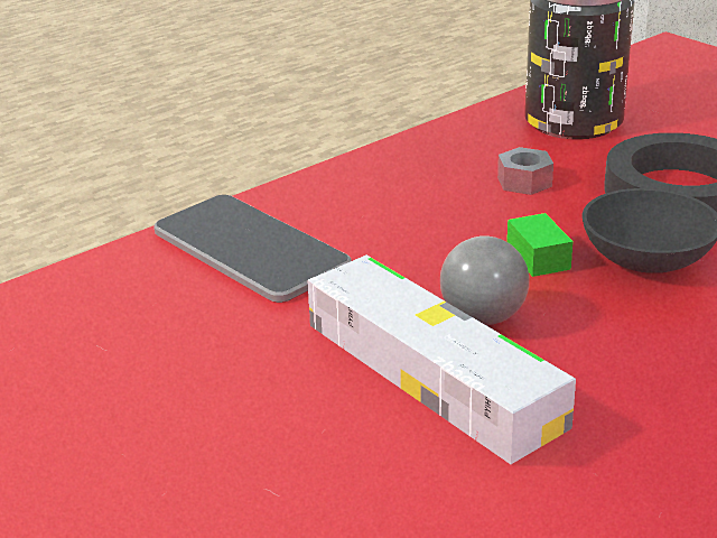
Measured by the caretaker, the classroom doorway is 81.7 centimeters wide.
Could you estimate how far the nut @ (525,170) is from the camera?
92.6 centimeters.

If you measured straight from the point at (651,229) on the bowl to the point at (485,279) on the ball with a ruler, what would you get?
18.5 centimeters.

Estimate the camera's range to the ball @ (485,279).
74.4 centimeters.

